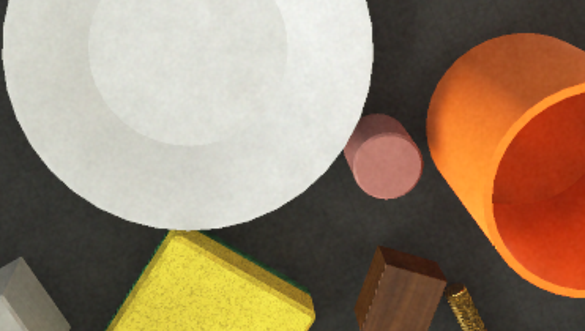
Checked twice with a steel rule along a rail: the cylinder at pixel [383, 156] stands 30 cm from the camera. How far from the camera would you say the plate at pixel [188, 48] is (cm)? 31 cm from the camera.
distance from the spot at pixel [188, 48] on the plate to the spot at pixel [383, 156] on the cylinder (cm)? It comes to 7 cm.
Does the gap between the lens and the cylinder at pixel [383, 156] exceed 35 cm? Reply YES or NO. NO
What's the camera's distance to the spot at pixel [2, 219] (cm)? Depth: 32 cm.
